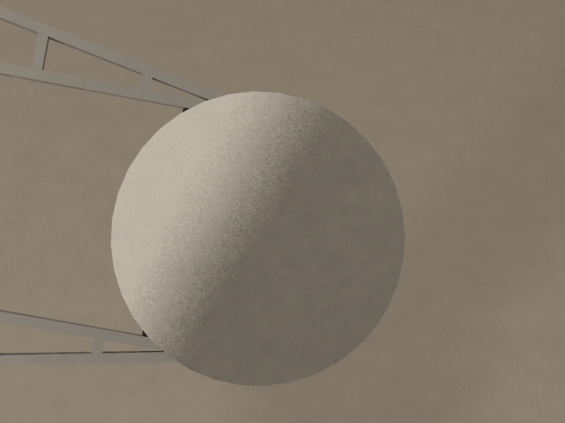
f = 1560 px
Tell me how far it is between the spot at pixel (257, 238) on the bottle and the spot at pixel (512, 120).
about 259.1 cm
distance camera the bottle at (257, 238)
about 31.8 cm
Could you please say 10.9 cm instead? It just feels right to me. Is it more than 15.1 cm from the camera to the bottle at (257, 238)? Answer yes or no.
yes
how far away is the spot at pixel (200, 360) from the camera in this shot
about 31.6 cm
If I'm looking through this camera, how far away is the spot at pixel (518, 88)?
about 298 cm
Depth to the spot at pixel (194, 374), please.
about 220.9 cm
